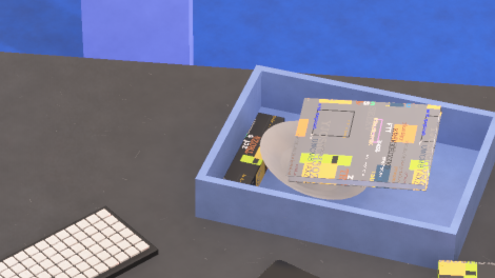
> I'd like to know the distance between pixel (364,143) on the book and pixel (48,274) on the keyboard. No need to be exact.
0.5 metres.
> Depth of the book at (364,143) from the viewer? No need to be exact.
3.4 metres.
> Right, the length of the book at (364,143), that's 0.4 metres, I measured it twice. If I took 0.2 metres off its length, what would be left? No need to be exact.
0.2 metres.
